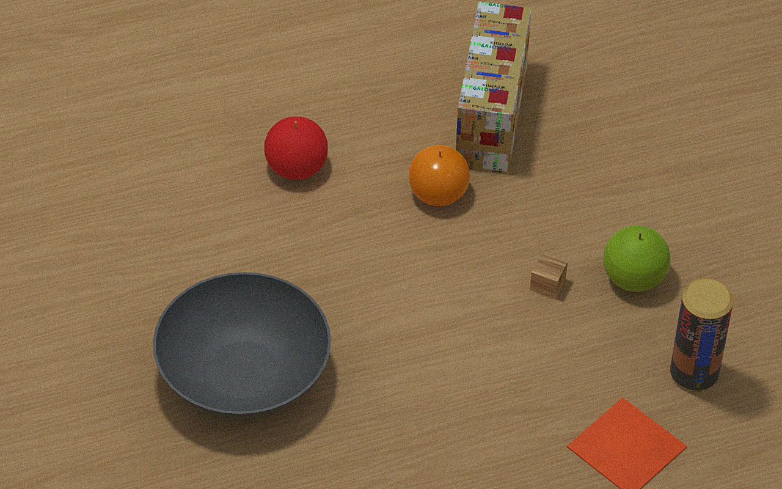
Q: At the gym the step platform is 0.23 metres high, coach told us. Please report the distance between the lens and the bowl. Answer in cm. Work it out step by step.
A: Actual size: about 18.8 cm
Endpoints: (153, 351), (330, 339)
Apparent size = sqrt((330 - 153)^2 + (351 - 339)^2) = 177 px
Focal length: about 2460 px
Distance from the camera = focal length * actual size / apparent size = 2460 * 18.8 / 177 = 261.3 cm
